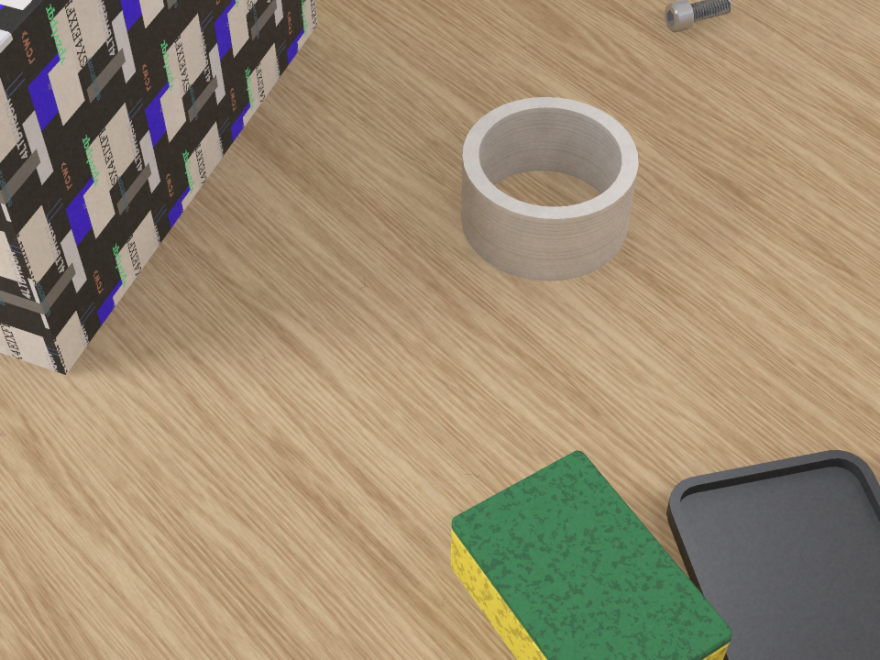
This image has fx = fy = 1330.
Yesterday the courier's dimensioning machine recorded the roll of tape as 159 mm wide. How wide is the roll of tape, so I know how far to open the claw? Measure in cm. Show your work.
True span = 15.9 cm (given)
No estimate is needed, so the answer is 15.9 cm.
